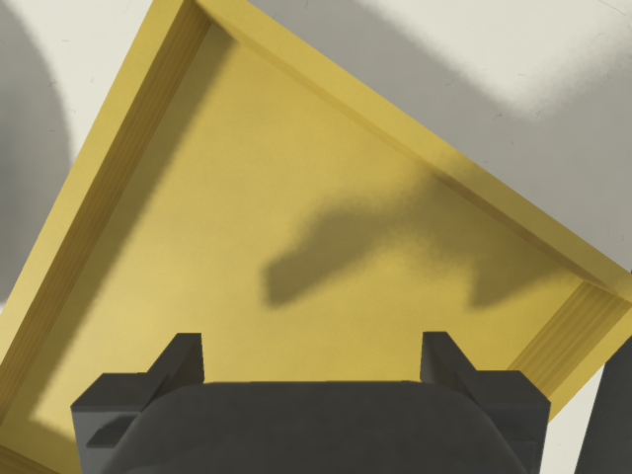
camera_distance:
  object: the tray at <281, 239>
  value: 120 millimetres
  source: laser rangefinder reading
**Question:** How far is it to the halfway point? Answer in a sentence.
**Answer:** Going by the figure you gave, it's 60 millimetres.

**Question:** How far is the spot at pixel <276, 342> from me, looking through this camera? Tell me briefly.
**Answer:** Depth: 129 millimetres.

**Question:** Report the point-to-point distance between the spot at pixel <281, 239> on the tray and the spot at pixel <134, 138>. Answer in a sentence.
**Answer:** I get 54 millimetres.

